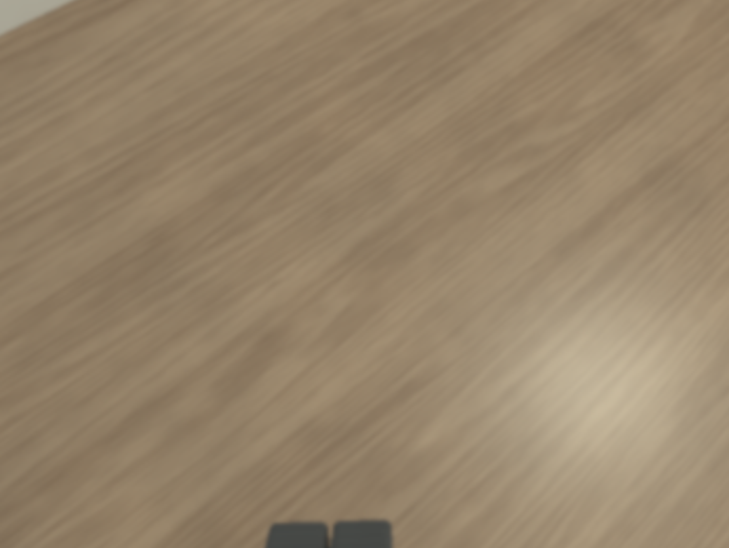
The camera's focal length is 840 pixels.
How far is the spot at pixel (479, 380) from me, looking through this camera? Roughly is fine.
approximately 40 cm

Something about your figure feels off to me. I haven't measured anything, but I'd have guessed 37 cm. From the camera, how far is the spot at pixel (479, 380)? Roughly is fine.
approximately 40 cm

